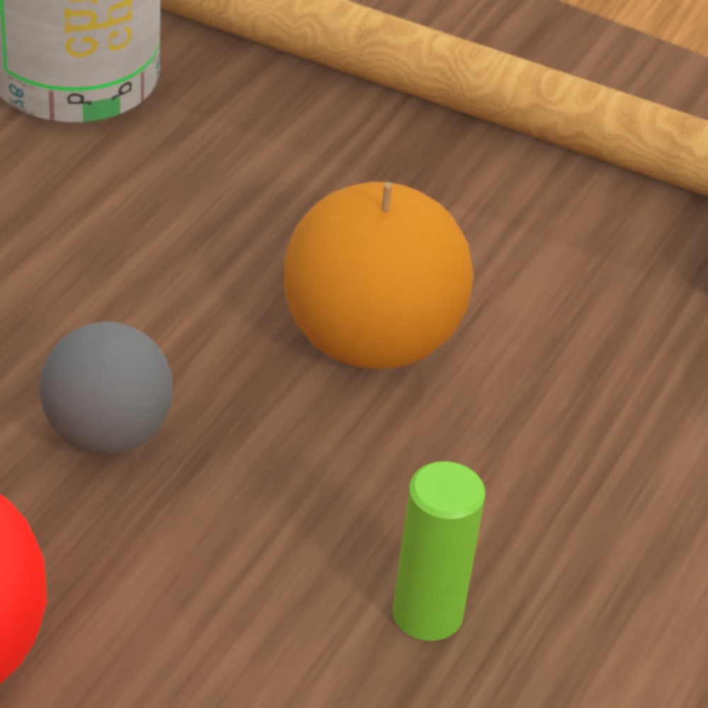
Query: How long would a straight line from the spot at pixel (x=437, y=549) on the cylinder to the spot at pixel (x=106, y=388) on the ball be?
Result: 11.2 centimeters
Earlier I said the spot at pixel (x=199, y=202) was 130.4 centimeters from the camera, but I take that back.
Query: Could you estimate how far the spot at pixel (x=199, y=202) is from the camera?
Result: 72.1 centimeters
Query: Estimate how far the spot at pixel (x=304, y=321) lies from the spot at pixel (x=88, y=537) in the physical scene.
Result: 9.6 centimeters
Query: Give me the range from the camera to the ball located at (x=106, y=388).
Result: 60.8 centimeters
